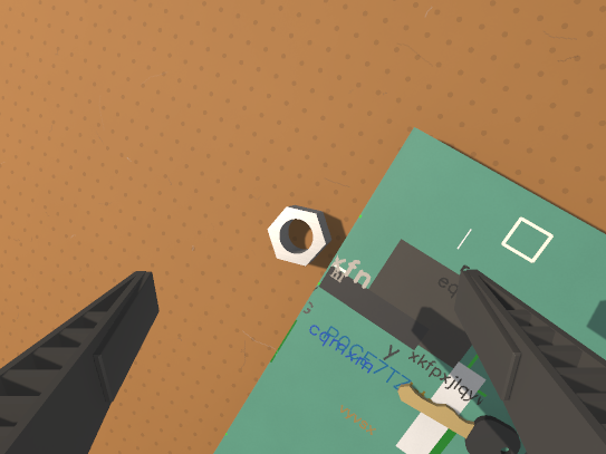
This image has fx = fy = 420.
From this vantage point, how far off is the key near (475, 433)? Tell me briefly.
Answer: The camera is 0.179 m from the key near (475, 433).
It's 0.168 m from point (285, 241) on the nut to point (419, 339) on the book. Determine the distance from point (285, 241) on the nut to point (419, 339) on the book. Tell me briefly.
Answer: Straight line: 0.168 m.
